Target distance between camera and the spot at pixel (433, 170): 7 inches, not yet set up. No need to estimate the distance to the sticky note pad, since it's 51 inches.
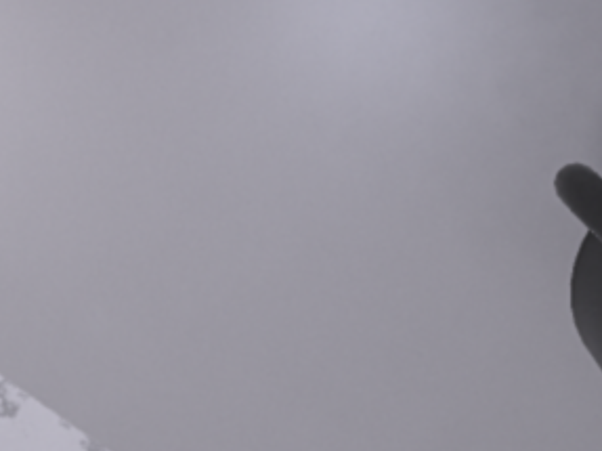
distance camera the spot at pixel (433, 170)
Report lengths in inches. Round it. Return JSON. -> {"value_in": 10}
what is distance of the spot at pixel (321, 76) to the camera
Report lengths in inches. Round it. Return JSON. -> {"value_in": 9}
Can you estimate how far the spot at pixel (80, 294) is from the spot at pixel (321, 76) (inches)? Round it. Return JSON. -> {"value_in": 4}
